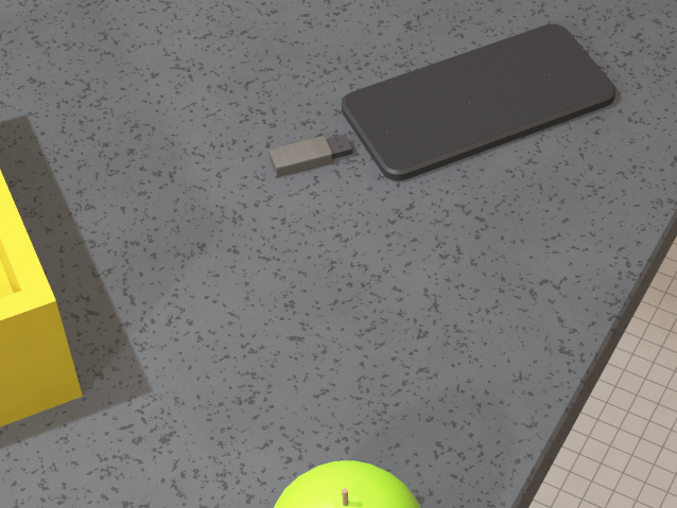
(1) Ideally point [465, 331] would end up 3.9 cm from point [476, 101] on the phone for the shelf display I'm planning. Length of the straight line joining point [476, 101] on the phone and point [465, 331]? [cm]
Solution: ~15.5 centimeters
